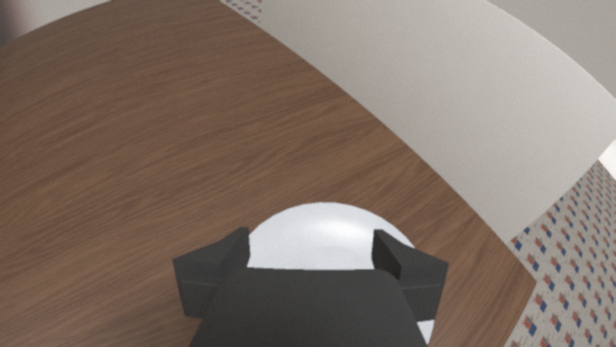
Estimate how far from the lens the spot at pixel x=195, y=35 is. Measured from the camera, the spot at pixel x=195, y=35 is 47.2 cm away.
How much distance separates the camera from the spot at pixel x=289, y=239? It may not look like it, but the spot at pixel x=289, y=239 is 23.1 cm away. The range from the camera to the spot at pixel x=289, y=239 is 23.1 cm.
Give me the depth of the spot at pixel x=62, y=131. The spot at pixel x=62, y=131 is at a depth of 27.5 cm.
